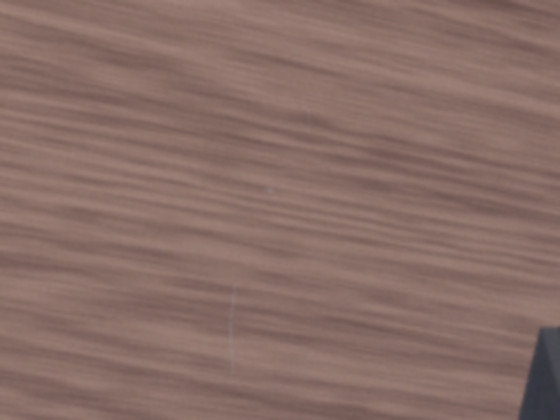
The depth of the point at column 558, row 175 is 480 millimeters.
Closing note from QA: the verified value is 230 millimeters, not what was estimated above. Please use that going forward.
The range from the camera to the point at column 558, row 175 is 230 millimeters.
